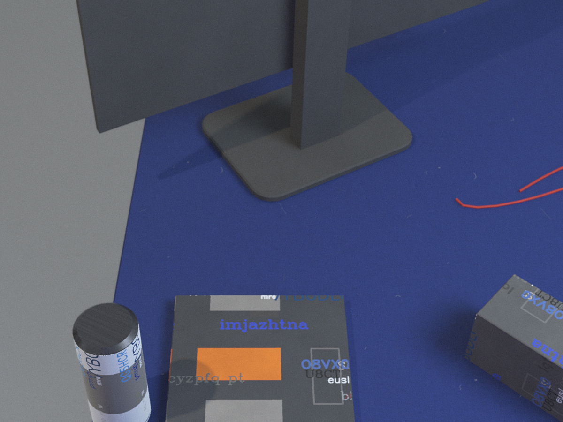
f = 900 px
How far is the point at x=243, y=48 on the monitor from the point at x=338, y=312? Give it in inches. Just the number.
11.7
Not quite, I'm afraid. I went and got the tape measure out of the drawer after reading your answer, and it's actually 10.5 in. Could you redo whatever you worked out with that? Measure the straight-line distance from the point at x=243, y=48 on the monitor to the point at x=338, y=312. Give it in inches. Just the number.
10.5
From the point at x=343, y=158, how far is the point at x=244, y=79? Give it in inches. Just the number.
5.7
